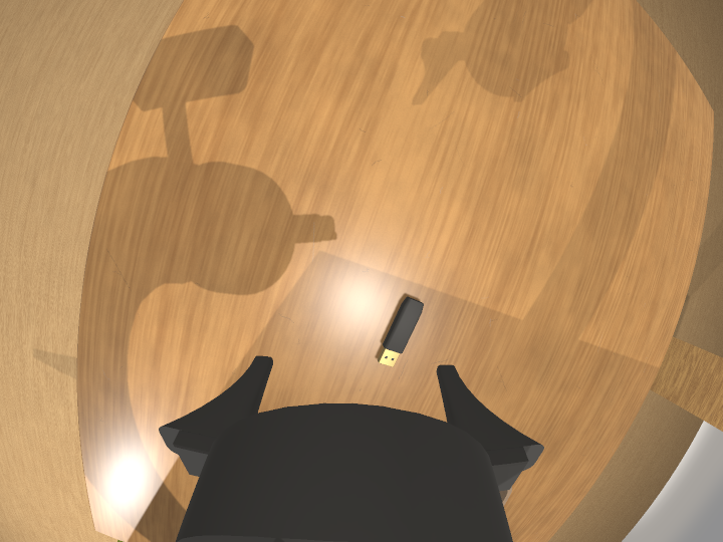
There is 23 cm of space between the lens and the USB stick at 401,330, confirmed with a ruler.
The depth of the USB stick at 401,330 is 23 cm.
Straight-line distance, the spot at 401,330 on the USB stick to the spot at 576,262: 18 cm.
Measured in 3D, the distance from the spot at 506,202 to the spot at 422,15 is 15 cm.
